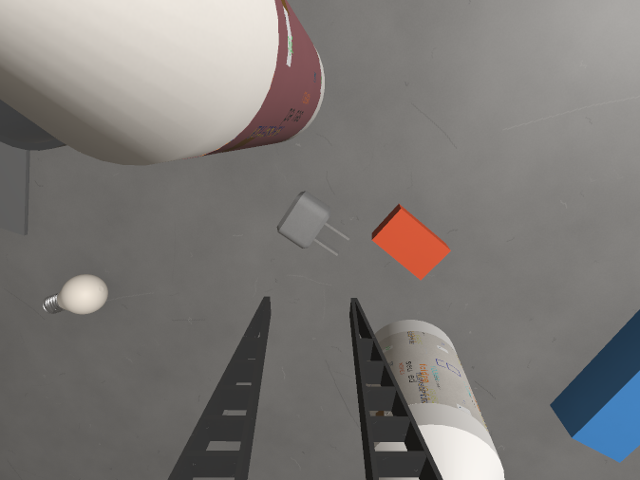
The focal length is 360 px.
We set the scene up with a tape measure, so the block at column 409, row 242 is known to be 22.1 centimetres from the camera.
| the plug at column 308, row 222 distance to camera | 21.8 centimetres |
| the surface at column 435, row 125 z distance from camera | 21.4 centimetres |
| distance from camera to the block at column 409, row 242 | 22.1 centimetres |
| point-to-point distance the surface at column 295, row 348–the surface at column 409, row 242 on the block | 12 centimetres |
